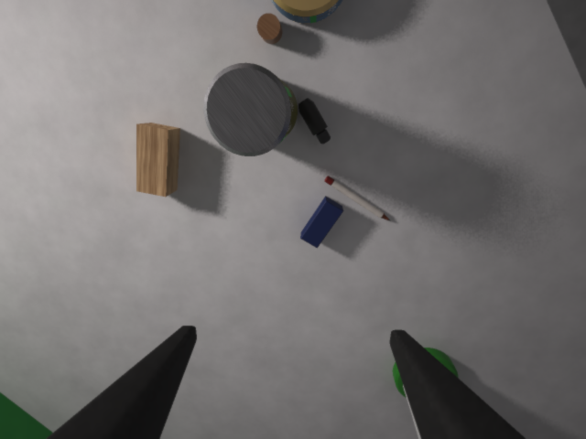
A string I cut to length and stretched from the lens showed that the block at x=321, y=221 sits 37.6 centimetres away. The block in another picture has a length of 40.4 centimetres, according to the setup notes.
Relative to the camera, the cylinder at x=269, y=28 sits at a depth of 31 centimetres.
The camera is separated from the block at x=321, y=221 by 37.6 centimetres.
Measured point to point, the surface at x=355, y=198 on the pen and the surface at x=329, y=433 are 42.2 centimetres apart.
